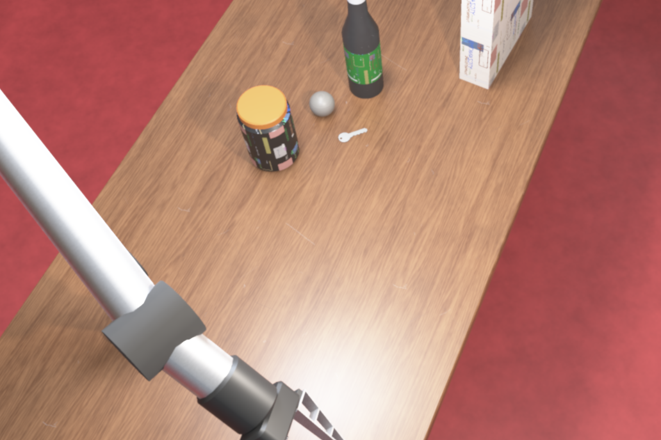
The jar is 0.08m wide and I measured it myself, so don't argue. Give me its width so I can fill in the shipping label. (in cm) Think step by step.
Physical span = 8.0 cm (from the question)
There's nothing to calculate: the width is 8.0 cm.
